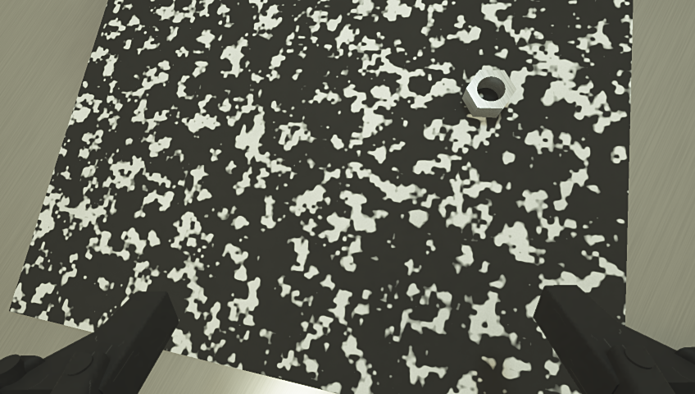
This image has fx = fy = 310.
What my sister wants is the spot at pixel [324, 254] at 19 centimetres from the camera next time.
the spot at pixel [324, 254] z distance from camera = 15 centimetres
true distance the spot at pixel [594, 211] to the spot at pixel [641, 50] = 8 centimetres
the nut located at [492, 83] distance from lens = 15 centimetres
